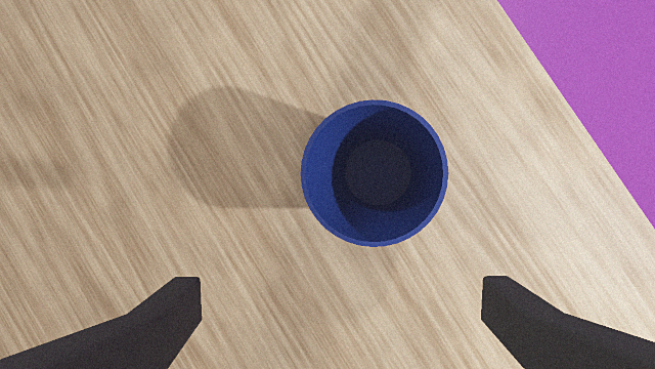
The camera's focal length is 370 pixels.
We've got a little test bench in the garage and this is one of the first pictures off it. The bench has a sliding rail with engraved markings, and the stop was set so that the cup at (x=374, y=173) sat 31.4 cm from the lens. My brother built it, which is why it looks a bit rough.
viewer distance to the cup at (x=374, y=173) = 31.4 cm
